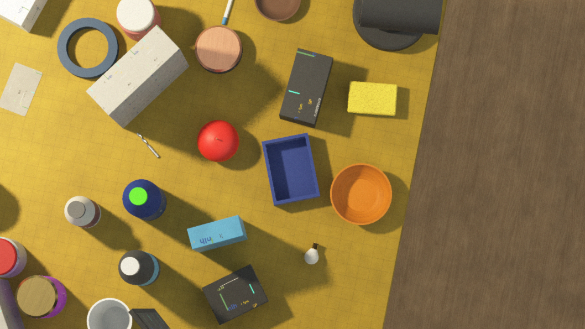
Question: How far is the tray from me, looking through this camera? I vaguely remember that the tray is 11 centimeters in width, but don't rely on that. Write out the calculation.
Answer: Actual size ~ 8.5 cm
Opposite edges: (267, 173), (313, 164)
Size in pixels = sqrt((313 - 267)**2 + (173 - 164)**2) = 47 px
Focal length ~ 1700 px
Depth = focal length * actual size / size in pixels = 1700 * 8.5 / 47 = 307.4 cm
